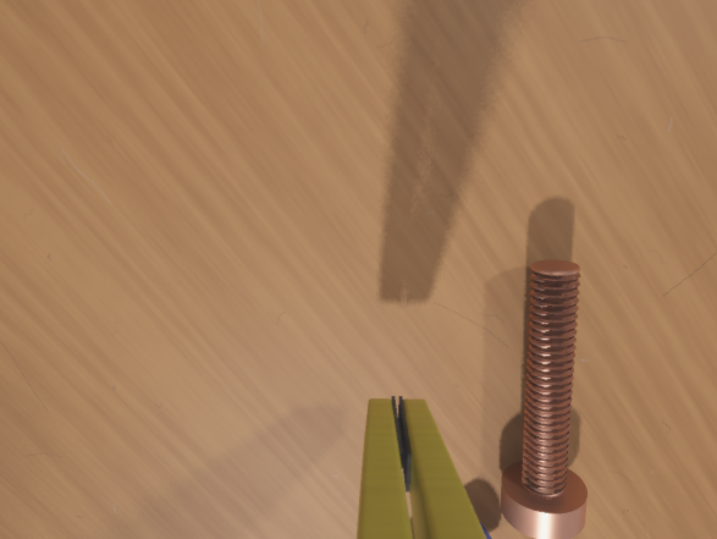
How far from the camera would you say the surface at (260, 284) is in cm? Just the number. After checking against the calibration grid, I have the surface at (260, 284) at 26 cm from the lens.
26
